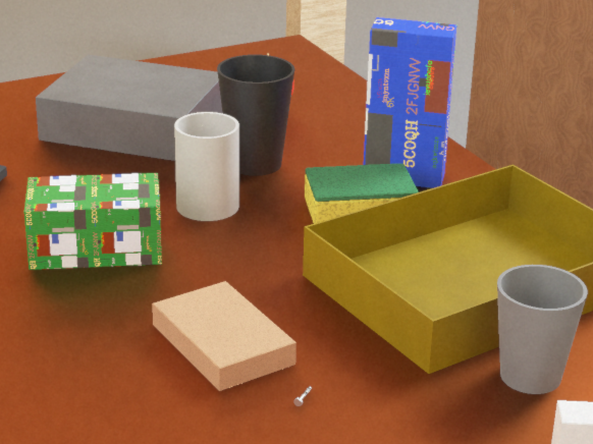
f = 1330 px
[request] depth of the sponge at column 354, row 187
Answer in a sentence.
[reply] The camera is 136.1 centimetres from the sponge at column 354, row 187.
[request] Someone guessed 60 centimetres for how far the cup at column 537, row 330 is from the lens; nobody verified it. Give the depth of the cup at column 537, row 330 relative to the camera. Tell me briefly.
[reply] Depth: 107.1 centimetres.
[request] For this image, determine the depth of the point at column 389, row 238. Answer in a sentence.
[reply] Its depth is about 131.6 centimetres.
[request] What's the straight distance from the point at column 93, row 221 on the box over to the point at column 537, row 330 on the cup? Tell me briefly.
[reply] Around 43.5 centimetres, point to point.
